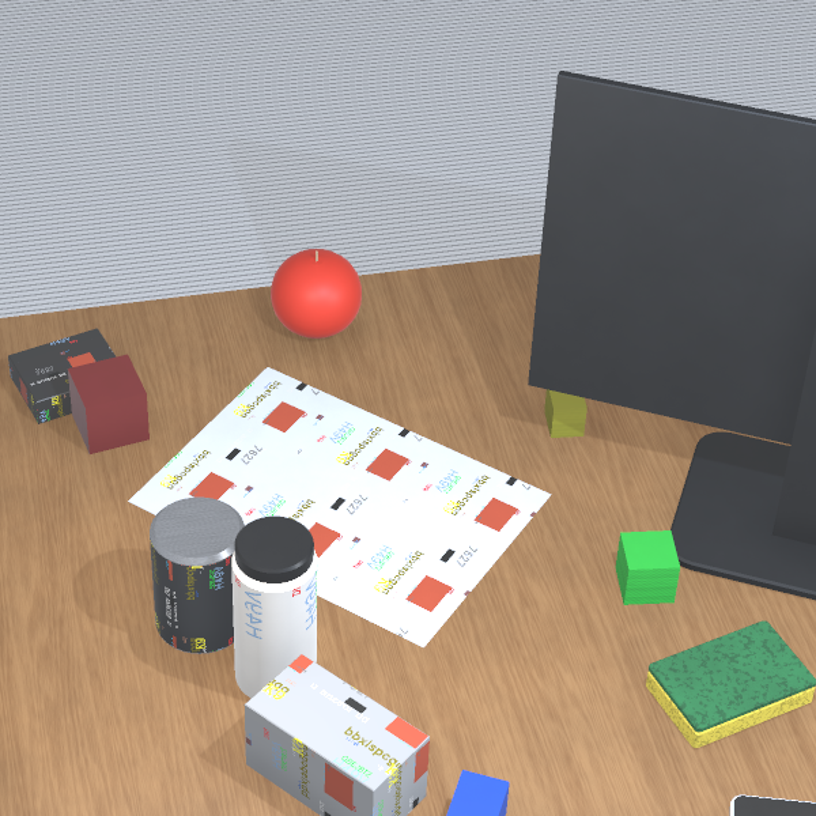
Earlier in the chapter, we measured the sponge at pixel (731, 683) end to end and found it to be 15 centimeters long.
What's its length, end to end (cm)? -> 15 centimeters
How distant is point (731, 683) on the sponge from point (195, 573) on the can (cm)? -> 55 centimeters
